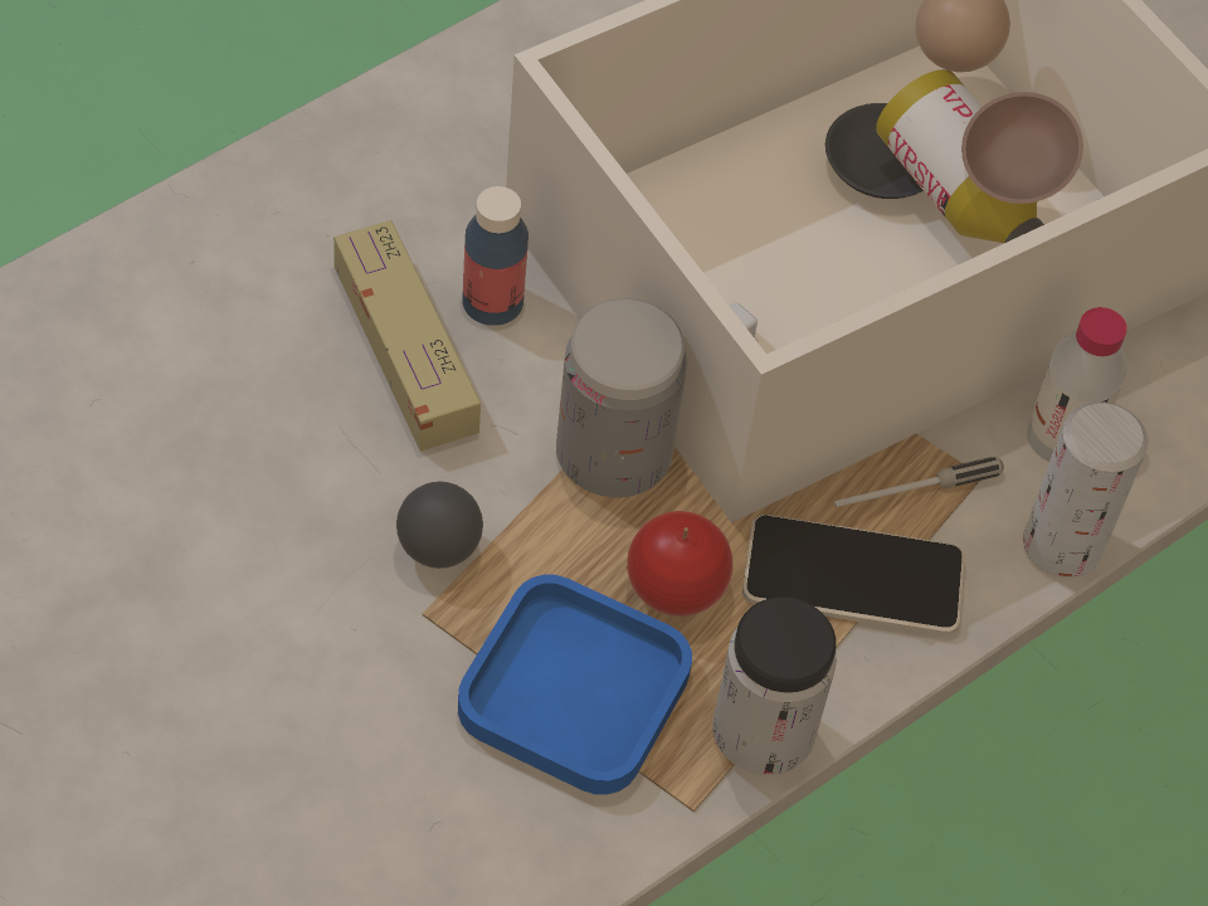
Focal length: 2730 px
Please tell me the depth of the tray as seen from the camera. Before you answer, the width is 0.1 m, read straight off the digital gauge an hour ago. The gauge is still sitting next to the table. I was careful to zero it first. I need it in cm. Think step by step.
Physical size ≈ 10.0 cm, as given
Opposite edges: (487, 639), (662, 726)
Apparent size = √((662 − 487)² + (726 − 639)²) = 195 px
Depth = focal length × physical size ÷ apparent size = 2730 × 10.0 ÷ 195 = 140.0 cm
